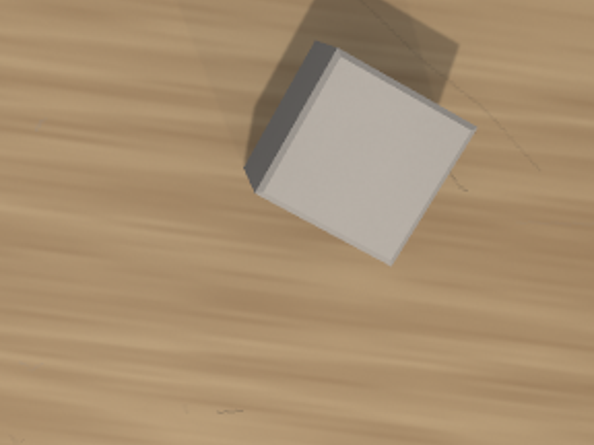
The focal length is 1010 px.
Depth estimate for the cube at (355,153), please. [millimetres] ~210 millimetres
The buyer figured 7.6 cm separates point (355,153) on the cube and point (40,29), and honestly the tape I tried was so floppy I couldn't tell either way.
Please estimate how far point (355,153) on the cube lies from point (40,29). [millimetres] ~78 millimetres
